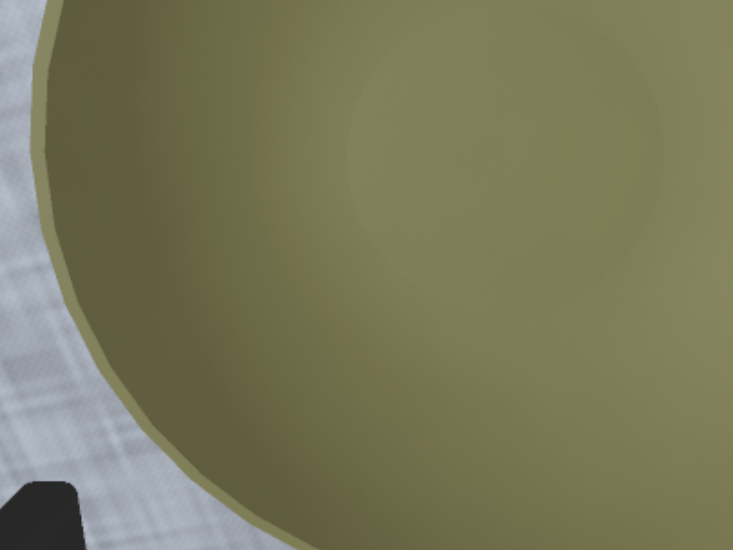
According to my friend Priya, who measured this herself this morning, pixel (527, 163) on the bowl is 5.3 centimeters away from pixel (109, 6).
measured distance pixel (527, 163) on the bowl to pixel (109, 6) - 5.3 centimeters
